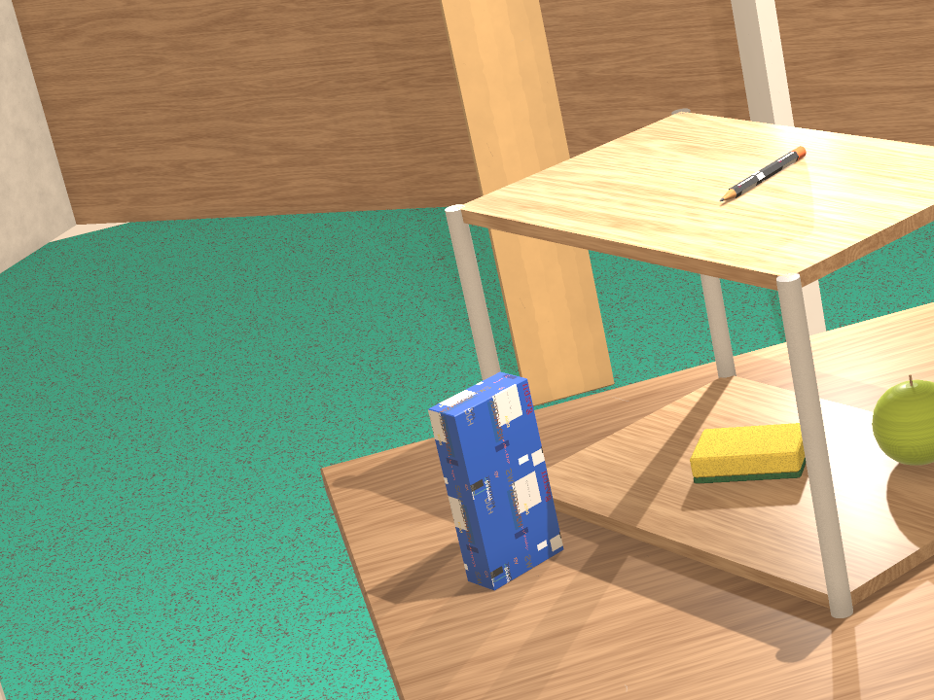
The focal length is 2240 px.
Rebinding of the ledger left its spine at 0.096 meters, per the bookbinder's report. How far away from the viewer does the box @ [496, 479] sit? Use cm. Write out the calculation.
Physical span ≈ 18.2 cm
Edges: (475, 385), (519, 575)
Apparent span = √((519 - 475)² + (575 - 385)²) = 195 px
Distance from the camera = focal length · physical span / apparent span = 2240 · 18.2 / 195 = 209.1 cm
